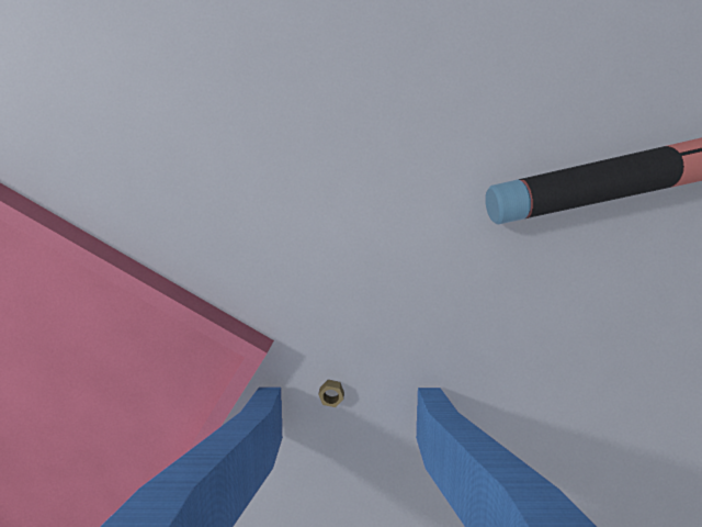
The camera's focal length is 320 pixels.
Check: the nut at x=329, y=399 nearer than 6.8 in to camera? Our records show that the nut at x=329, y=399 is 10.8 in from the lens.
No
